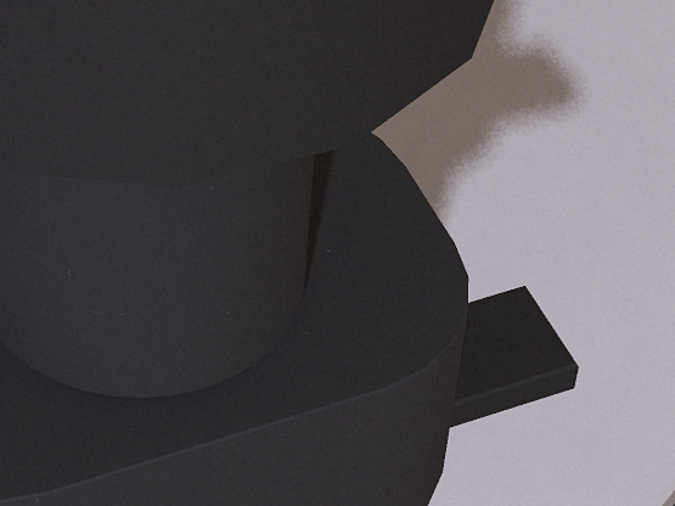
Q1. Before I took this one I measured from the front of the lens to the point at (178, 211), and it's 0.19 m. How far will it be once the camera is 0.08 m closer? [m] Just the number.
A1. 0.11

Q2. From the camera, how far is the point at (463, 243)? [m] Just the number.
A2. 0.43

